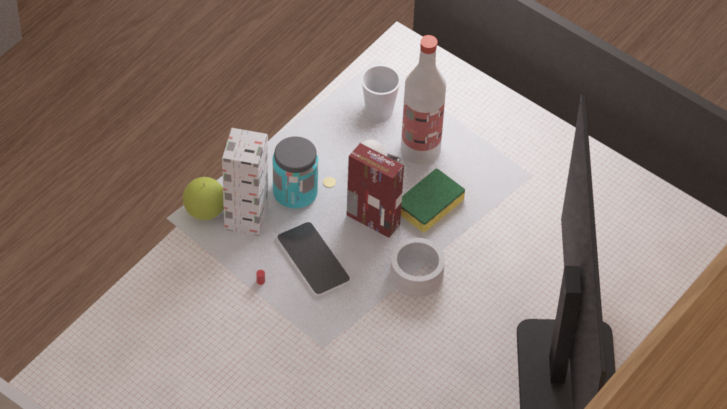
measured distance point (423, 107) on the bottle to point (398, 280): 32 centimetres
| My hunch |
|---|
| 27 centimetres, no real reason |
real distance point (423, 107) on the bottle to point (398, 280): 32 centimetres
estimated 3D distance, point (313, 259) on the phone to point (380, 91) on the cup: 41 centimetres
